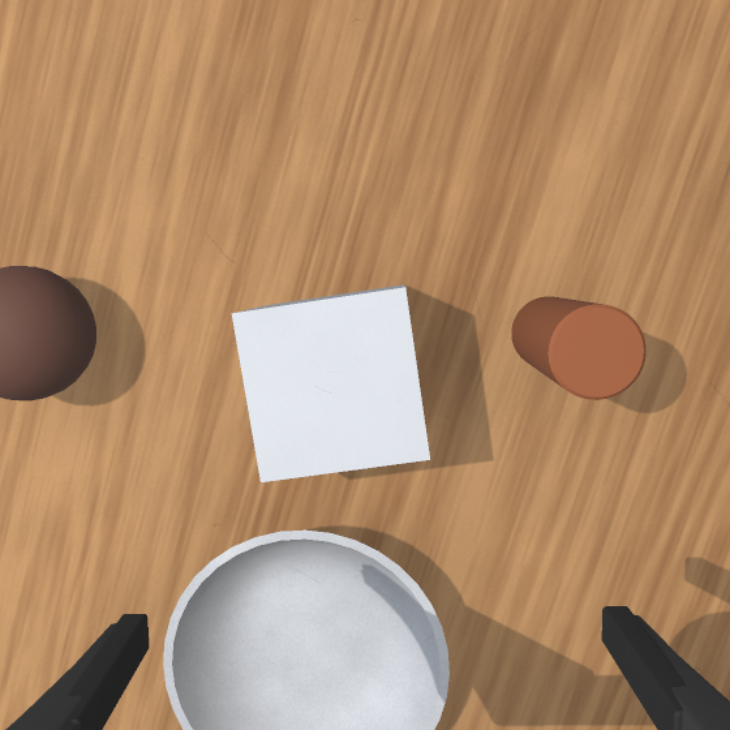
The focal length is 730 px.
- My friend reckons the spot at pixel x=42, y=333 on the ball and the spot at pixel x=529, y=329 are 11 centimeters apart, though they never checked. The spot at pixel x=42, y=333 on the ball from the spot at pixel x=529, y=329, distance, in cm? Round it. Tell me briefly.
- 14 centimeters
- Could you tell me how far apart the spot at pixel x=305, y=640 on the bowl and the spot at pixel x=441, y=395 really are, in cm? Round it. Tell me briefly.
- That's roughly 10 centimeters.
